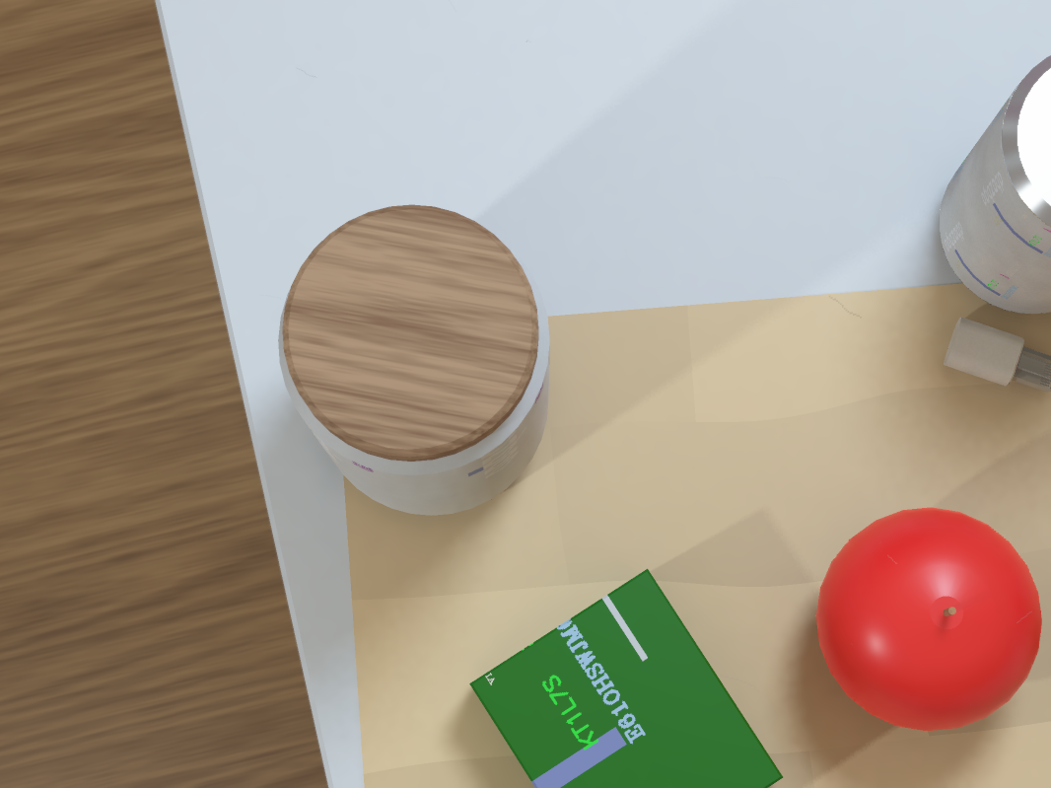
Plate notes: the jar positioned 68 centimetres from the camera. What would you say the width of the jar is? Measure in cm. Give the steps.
Depth ≈ 68.0 cm, as given
Endpoints: (315, 434), (534, 278)
Apparent span = sqrt((534 - 315)^2 + (434 - 278)^2) = 269 px
Focal length ≈ 2240 px
Physical span = depth * apparent span / focal length = 68.0 * 269 / 2240 = 8.2 cm
